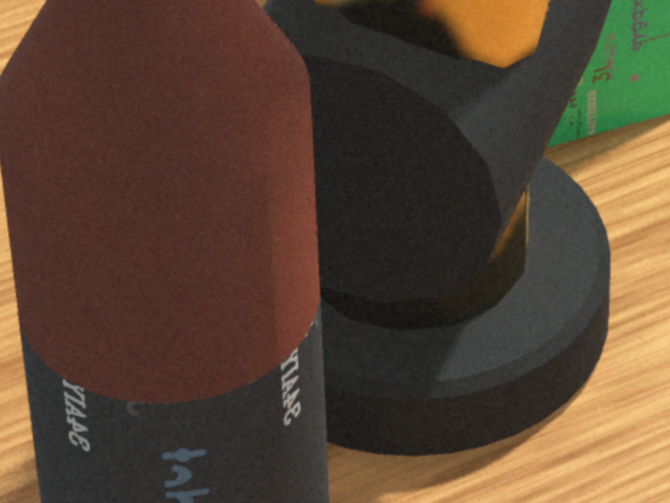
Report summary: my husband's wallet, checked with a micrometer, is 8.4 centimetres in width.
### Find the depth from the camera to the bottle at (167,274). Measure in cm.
107.5 centimetres

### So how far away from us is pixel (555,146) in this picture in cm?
141.1 centimetres

